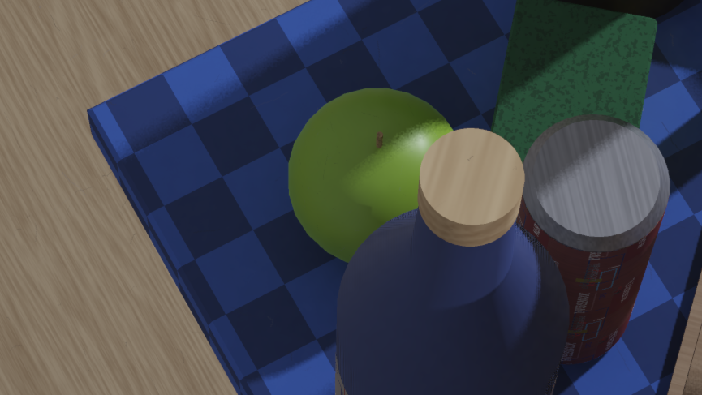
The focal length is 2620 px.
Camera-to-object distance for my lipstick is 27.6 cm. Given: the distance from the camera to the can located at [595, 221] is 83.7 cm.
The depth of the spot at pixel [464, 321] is 73.1 cm.
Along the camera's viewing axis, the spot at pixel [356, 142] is 91.5 cm out.
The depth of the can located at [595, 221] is 83.7 cm.
